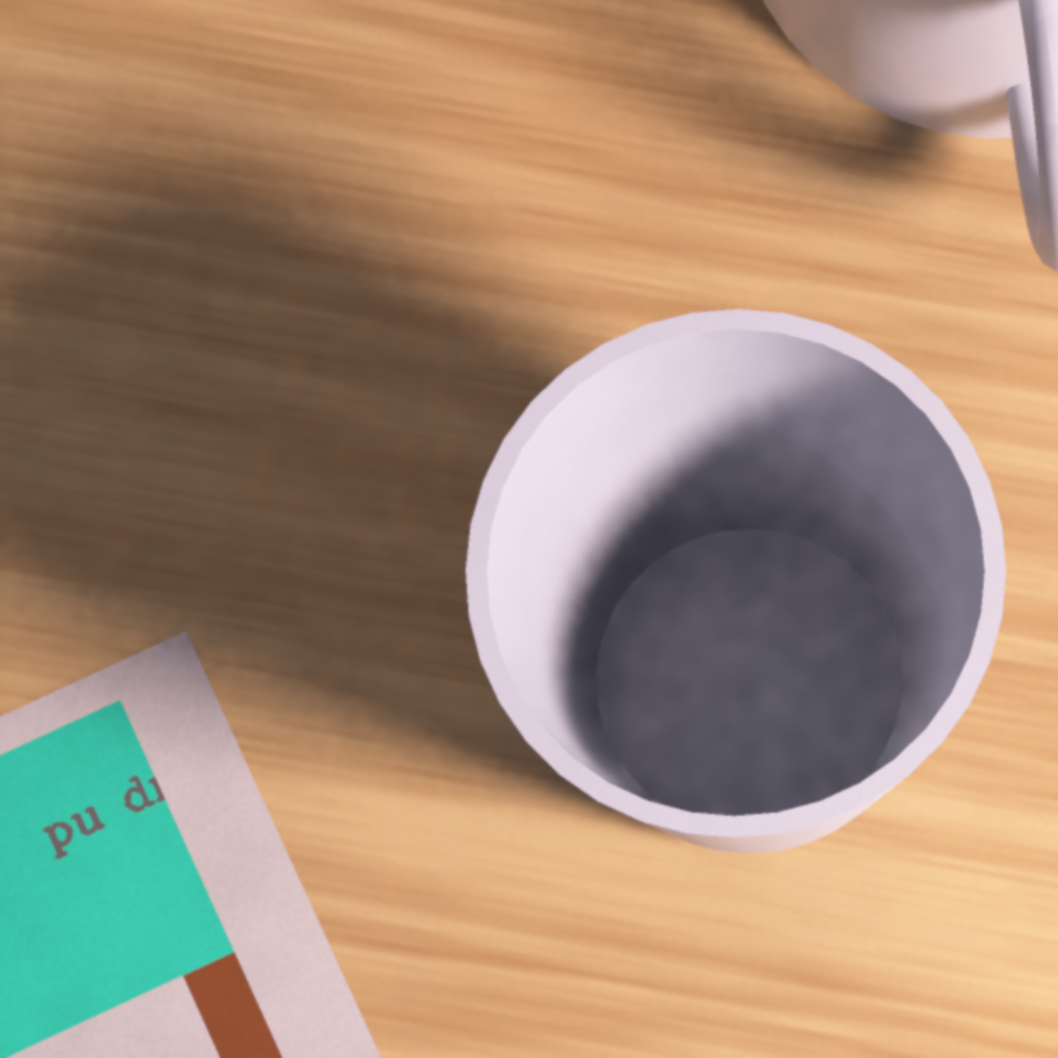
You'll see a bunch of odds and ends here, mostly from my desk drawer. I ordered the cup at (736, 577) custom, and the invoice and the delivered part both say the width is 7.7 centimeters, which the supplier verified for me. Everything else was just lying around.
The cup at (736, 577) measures 7.7 centimeters across.
